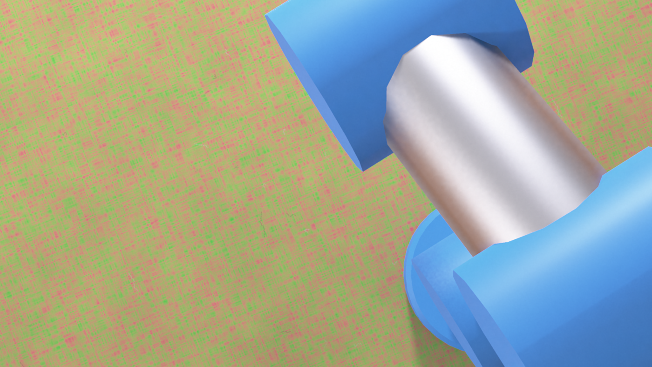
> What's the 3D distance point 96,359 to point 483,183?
52 cm
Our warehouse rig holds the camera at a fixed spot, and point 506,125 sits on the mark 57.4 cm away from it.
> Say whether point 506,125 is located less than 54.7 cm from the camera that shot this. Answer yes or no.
no
